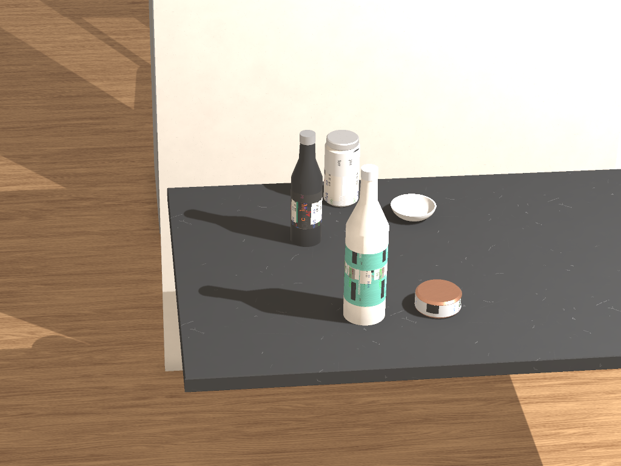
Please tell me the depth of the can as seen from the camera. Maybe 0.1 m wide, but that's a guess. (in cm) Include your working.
Physical size ~ 8.3 cm
Edges: (415, 298), (461, 298)
Size in the image = 461 - 415 = 46 px
Focal length ~ 1720 px
Distance from the camera = focal length * physical size / size in the image = 1720 * 8.3 / 46 = 310.3 cm
